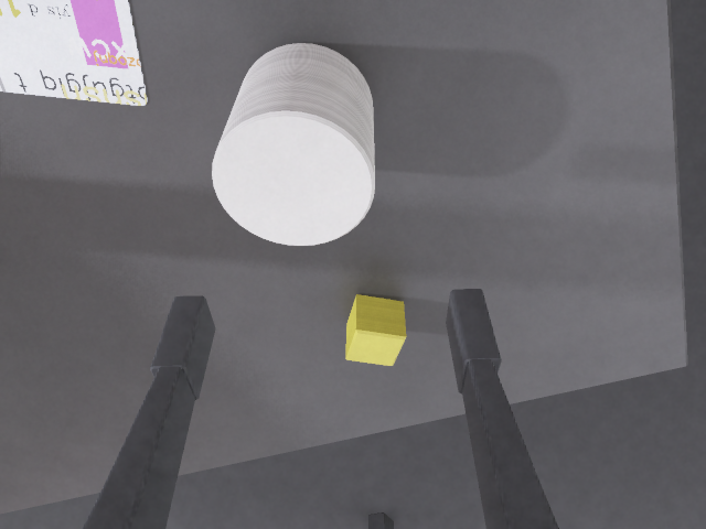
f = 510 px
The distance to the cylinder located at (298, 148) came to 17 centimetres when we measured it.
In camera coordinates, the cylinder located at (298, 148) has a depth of 17 centimetres.
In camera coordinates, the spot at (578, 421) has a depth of 221.4 centimetres.
